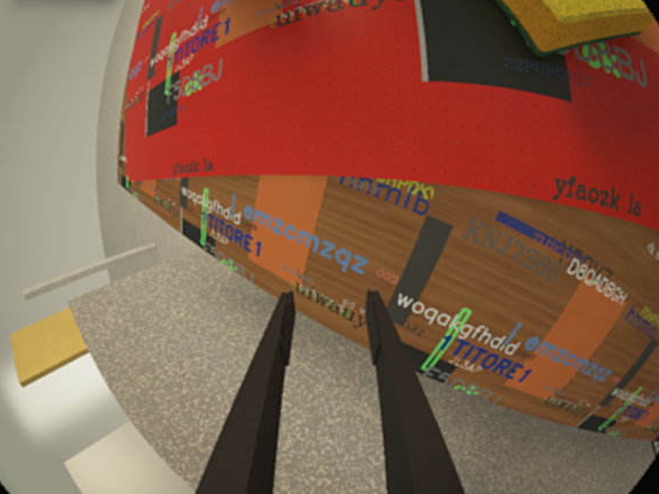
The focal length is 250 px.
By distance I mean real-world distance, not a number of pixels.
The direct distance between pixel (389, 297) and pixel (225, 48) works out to 22 cm.
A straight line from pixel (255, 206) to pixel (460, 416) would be 44 cm long.
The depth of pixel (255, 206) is 17 cm.
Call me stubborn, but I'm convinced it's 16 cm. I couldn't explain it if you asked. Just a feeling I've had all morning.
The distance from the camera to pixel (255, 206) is 17 cm.
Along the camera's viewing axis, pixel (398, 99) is 11 cm out.
